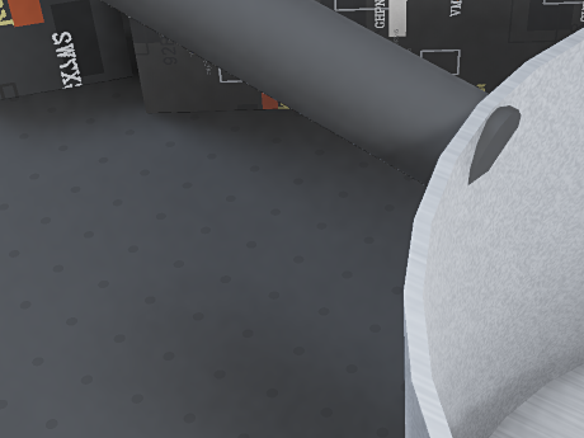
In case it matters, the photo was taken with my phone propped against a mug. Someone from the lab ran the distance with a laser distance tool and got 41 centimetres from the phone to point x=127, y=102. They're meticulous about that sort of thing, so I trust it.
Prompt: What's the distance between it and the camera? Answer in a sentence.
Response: Relative to the camera, point x=127, y=102 sits at a depth of 41 centimetres.

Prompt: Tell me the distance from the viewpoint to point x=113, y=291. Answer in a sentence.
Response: The distance between the lens and point x=113, y=291 is 33.9 centimetres.

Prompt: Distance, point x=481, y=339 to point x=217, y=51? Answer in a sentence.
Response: In the real scene, point x=481, y=339 and point x=217, y=51 are separated by 8.9 centimetres, point to point.

